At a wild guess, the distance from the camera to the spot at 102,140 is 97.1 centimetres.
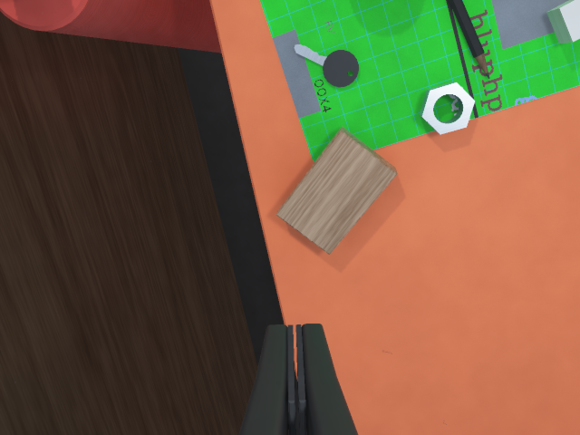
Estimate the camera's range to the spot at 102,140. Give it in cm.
84.9 cm
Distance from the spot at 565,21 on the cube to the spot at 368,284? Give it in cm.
23.4 cm
